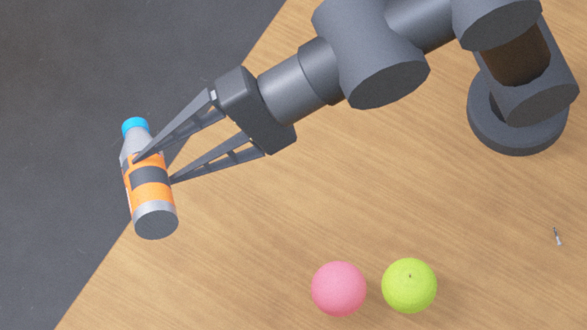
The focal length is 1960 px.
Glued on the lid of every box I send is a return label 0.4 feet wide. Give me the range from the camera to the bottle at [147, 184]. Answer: 7 feet
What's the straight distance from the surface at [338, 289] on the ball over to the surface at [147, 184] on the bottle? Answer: 1 foot
